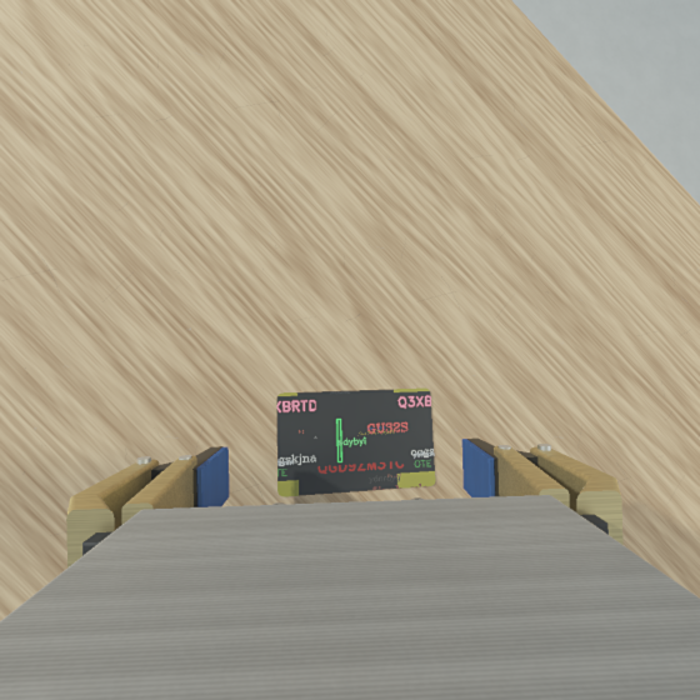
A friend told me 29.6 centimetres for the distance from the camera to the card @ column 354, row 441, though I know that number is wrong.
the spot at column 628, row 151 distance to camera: 24.7 centimetres.
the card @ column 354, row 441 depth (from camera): 20.1 centimetres.
